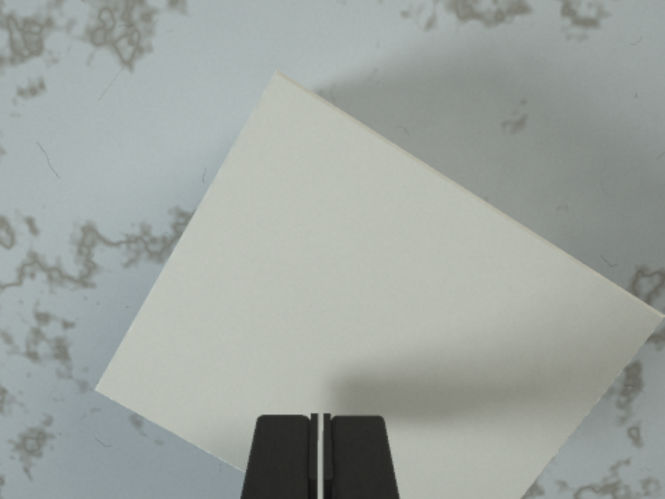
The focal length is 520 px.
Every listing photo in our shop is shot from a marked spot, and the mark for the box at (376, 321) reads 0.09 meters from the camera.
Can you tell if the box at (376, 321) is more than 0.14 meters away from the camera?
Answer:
Nope
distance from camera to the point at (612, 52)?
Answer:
0.13 meters
